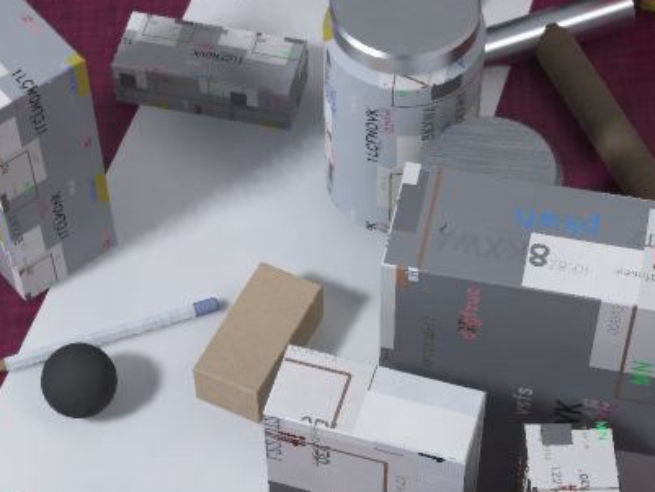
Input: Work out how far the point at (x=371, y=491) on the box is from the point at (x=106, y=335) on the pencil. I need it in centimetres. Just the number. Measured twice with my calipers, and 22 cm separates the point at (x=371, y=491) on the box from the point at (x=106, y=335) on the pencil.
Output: 22
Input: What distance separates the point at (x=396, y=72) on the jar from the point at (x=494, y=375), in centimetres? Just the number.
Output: 16.2
